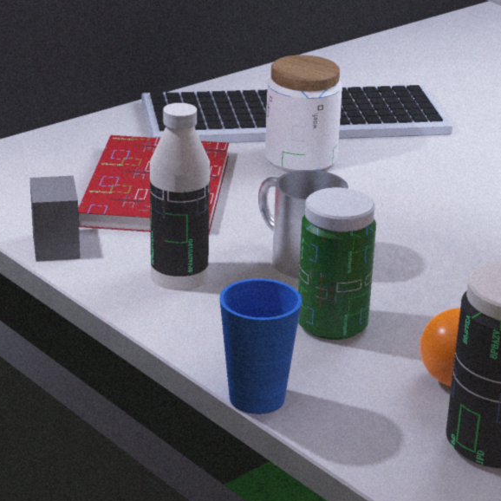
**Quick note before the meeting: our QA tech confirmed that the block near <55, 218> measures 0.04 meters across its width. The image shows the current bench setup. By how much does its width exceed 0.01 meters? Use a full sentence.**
It works out to 0.03 meters.

